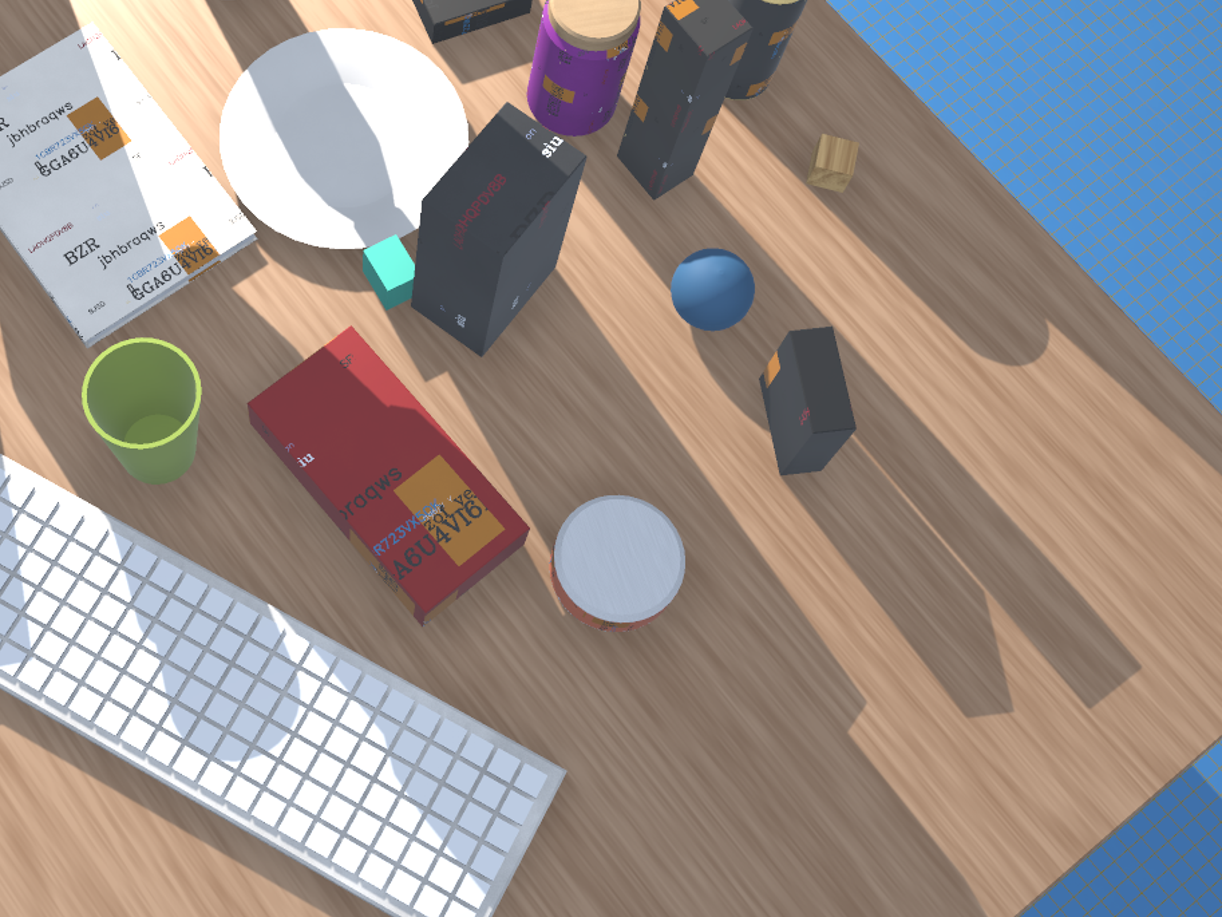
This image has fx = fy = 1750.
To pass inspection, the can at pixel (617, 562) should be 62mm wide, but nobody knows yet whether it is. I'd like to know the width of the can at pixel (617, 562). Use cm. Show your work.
Depth ≈ 112.1 cm
Edges: (559, 534), (676, 593)
Span in pixels = sqrt((676 - 559)^2 + (593 - 534)^2) = 131 px
Physical span = depth * span in pixels / focal length = 112.1 * 131 / 1750 = 8.4 cm
